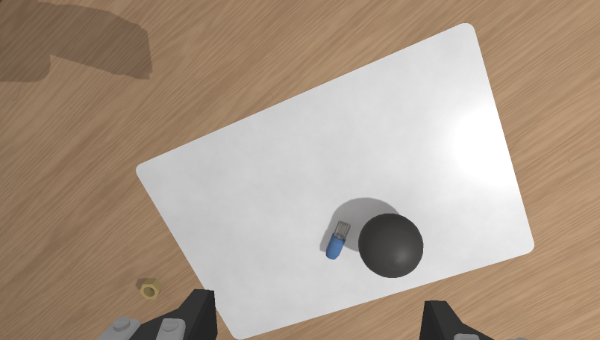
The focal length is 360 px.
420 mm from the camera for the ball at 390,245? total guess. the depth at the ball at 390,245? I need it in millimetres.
About 302 millimeters.
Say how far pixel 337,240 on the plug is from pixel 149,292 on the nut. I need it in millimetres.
About 219 millimeters.
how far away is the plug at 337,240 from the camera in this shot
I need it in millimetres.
About 349 millimeters.
